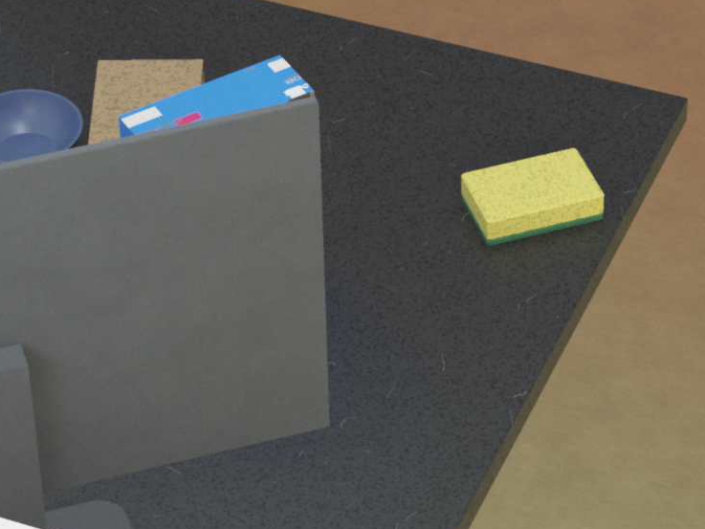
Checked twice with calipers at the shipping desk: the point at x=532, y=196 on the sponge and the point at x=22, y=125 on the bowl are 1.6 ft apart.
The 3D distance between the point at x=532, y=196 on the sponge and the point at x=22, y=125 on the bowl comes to 1.6 ft.
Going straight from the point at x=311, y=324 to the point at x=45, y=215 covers 0.8 ft.
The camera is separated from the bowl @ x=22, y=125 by 10.3 ft.
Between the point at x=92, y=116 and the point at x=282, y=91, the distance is 0.9 ft.
